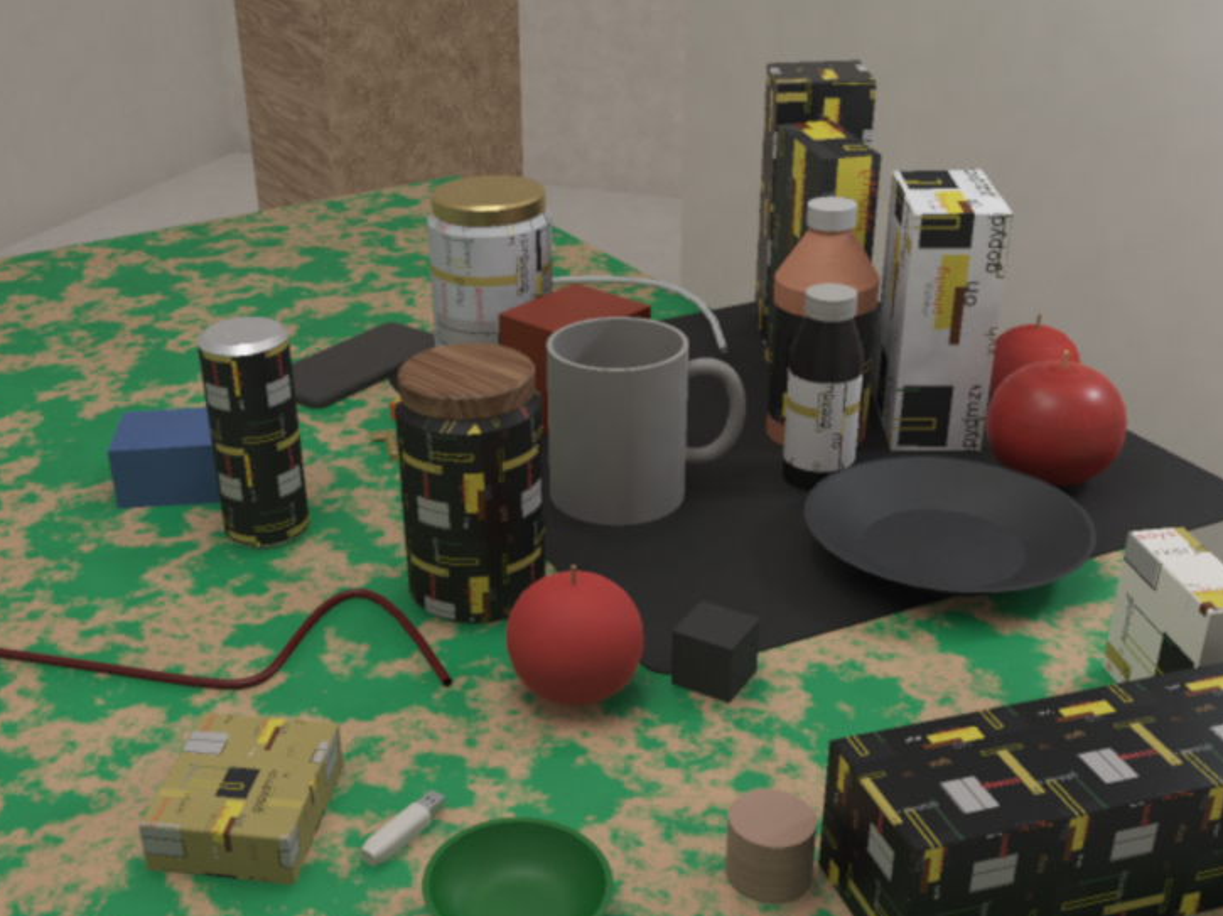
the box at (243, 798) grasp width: 7.3 centimeters
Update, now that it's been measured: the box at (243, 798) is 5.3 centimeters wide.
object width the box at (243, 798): 5.3 centimeters
